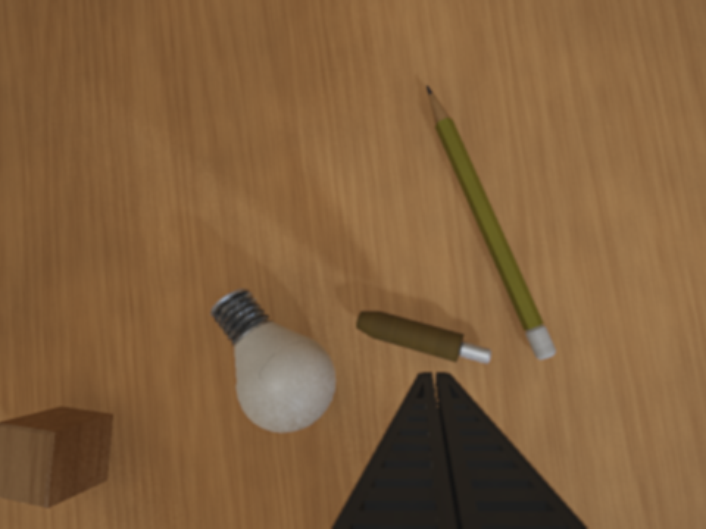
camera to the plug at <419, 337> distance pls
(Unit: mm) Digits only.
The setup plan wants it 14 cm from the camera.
161
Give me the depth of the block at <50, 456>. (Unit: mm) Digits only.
187
